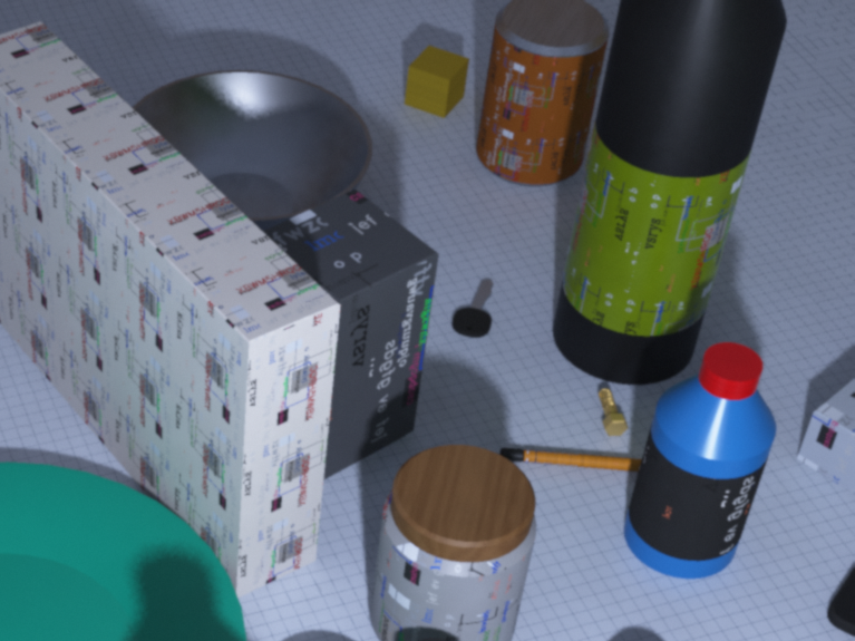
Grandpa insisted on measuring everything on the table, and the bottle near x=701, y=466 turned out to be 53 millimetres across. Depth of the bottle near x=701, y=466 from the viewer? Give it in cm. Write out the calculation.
True size ≈ 5.3 cm (as stated)
Edge pixels: (647, 441), (760, 478)
Size in pixels = √((760 − 647)² + (478 − 441)²) = 119 px
Focal length ≈ 1850 px
Distance from the camera = focal length × true size ÷ size in pixels = 1850 × 5.3 ÷ 119 = 82.4 cm
